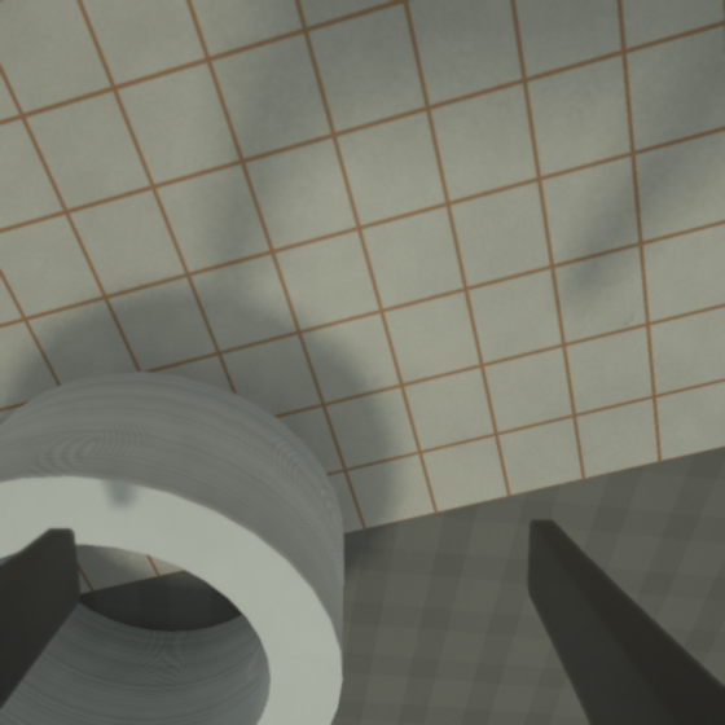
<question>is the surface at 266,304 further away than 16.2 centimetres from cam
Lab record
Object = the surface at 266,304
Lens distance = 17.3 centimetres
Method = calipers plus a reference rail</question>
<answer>Yes</answer>
